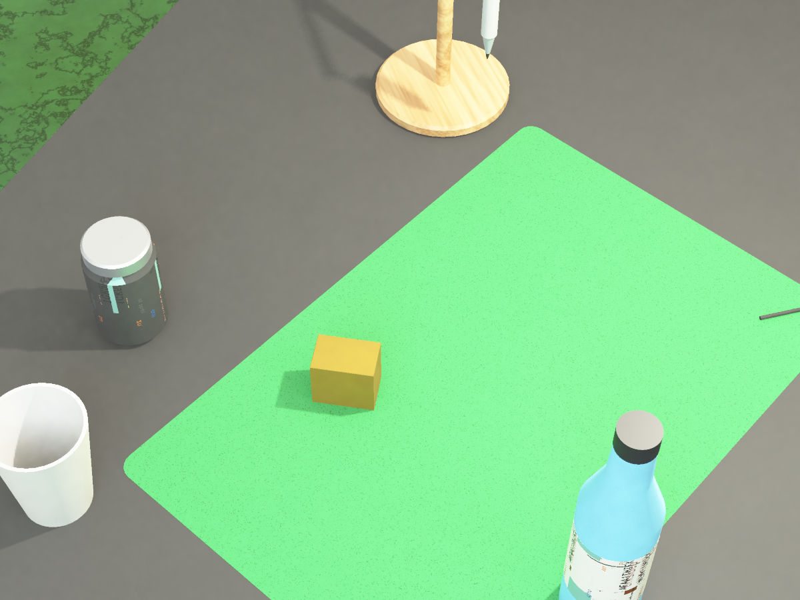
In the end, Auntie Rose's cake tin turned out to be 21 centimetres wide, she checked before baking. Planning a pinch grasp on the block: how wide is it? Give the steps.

Depth ≈ 116.5 cm
Endpoints: (310, 367), (380, 376)
Apparent span = sqrt((380 - 310)^2 + (376 - 367)^2) = 71 px
Focal length ≈ 1440 px
Physical span = depth * apparent span / focal length = 116.5 * 71 / 1440 = 5.7 cm
